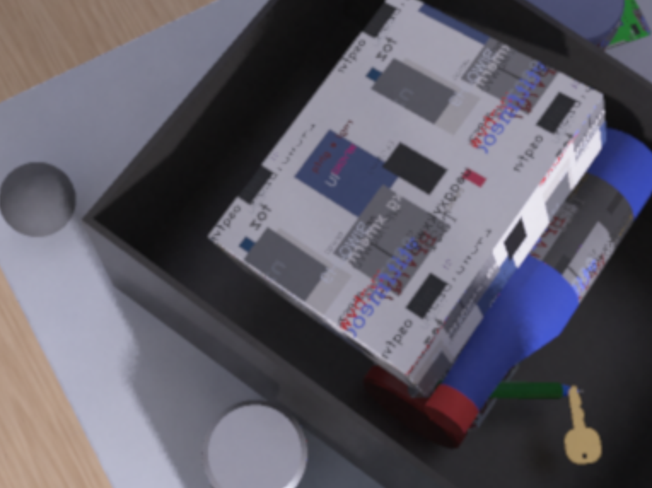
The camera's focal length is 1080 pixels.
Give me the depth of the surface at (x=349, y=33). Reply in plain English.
It's about 89.4 centimetres away.
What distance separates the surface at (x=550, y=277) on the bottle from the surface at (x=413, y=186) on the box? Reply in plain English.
My estimate is 11 centimetres.
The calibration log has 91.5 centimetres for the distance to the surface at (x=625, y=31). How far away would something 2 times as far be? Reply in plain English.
That comes to 183 centimetres.
